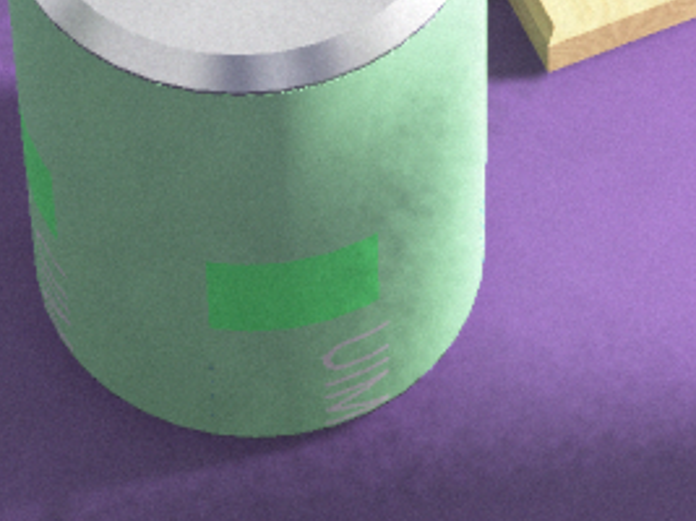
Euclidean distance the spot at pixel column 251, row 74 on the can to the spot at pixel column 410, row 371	10.1 cm
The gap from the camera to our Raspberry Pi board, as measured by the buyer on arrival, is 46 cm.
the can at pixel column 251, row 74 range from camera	97.3 cm
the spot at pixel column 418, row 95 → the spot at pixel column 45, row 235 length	8.2 cm
